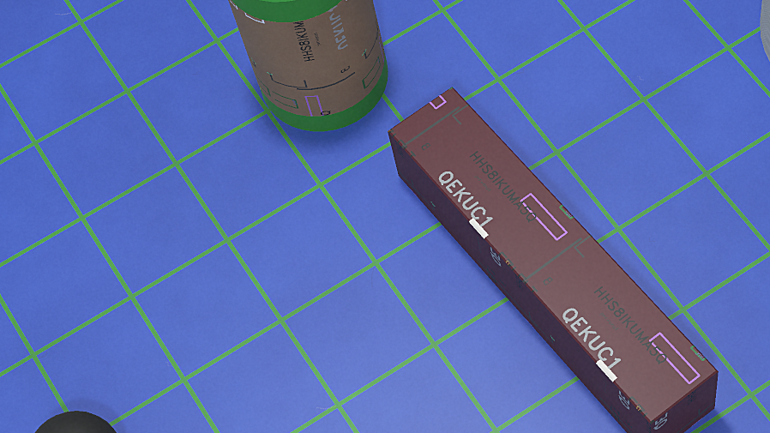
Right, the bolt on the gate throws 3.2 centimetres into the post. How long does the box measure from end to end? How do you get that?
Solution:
Depth: about 81.6 cm
Endpoints: (415, 112), (692, 424)
Span in the image = sqrt((692 - 415)^2 + (424 - 112)^2) = 417 px
Focal length: about 1740 px
Real span = depth * span in the image / focal length = 81.6 * 417 / 1740 = 19.6 cm
